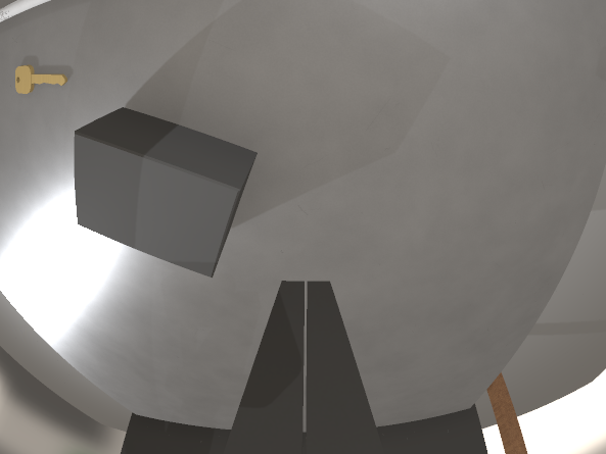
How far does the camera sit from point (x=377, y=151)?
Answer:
Roughly 140 mm
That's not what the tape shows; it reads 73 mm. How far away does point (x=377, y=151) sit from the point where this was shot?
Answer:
73 mm
